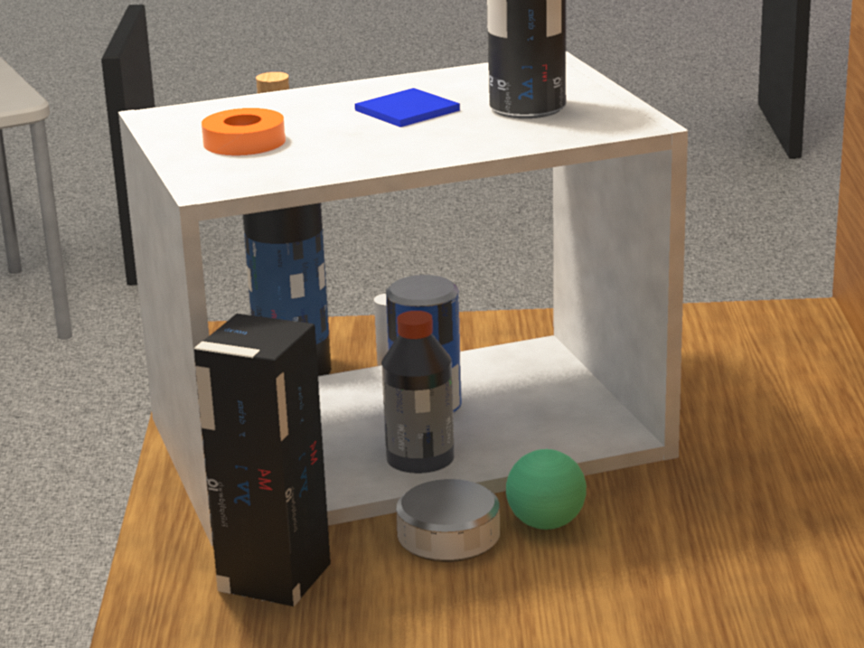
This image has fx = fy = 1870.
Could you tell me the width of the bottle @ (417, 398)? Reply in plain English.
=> 0.06 m, roughly.
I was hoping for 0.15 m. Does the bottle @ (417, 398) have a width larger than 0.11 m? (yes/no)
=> No
